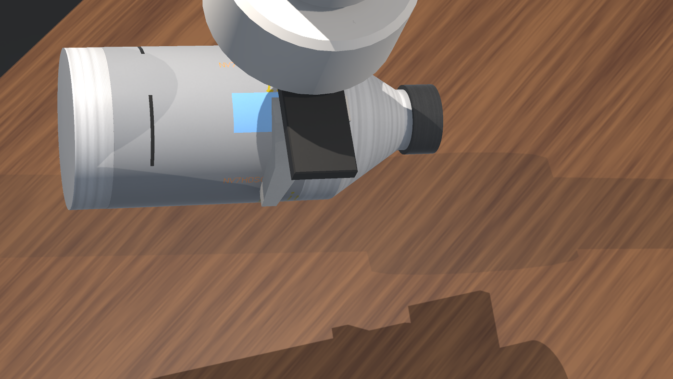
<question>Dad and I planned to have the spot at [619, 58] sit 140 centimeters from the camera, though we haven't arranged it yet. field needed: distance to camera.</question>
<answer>90.7 centimeters</answer>
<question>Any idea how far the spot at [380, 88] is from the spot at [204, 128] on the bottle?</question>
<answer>8.2 centimeters</answer>
